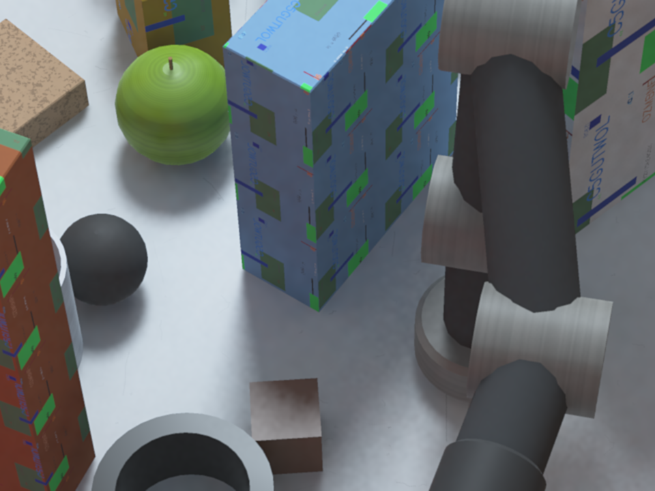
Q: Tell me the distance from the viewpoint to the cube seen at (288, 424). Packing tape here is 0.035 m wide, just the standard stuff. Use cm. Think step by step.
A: Actual size ≈ 3.9 cm
Opposite edges: (252, 429), (320, 424)
Apparent size = √((320 - 252)² + (429 - 424)²) = 68 px
Focal length ≈ 2200 px
Distance = focal length × actual size / apparent size = 2200 × 3.9 / 68 = 126.2 cm
